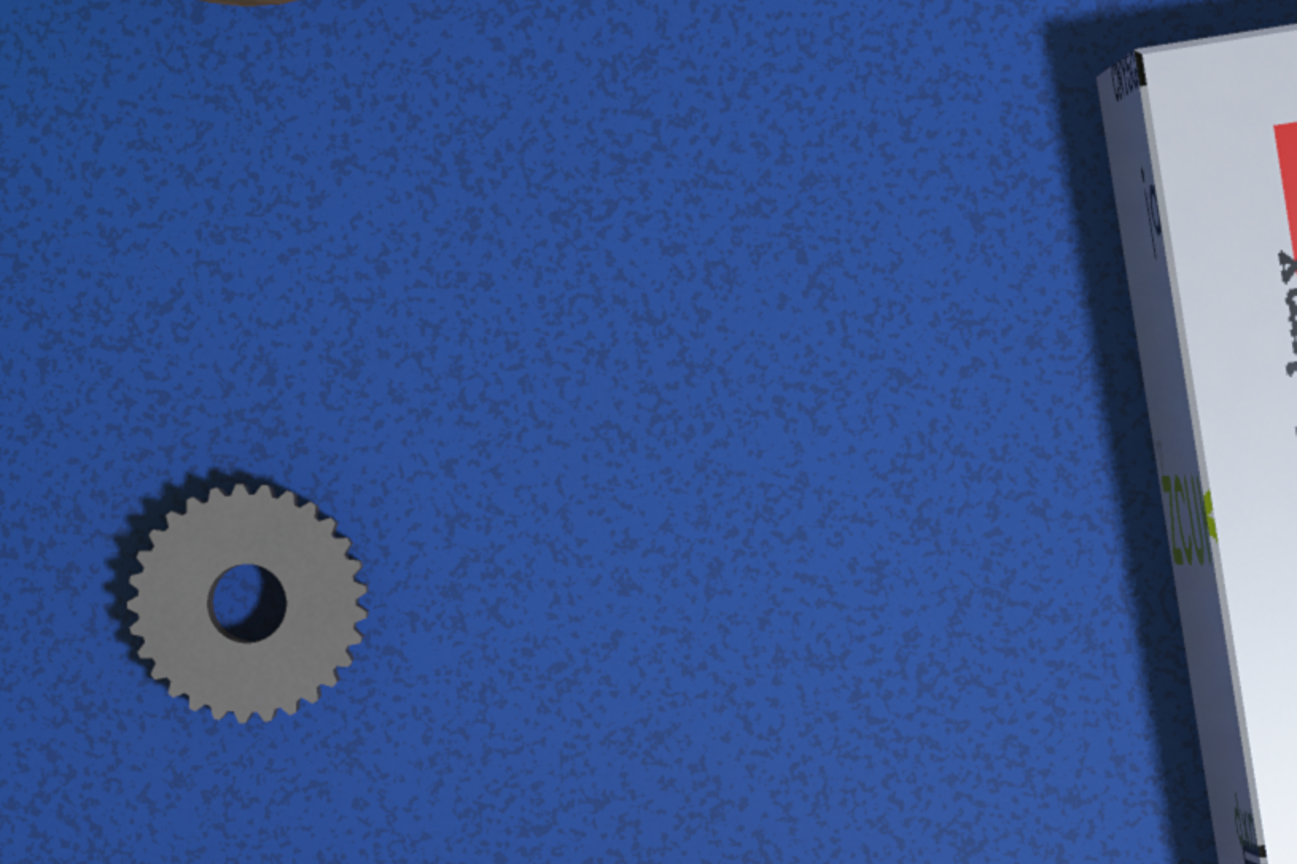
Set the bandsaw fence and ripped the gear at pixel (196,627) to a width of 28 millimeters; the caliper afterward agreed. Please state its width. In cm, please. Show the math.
Physical size = 2.8 cm (given)
Answer: 2.8 cm
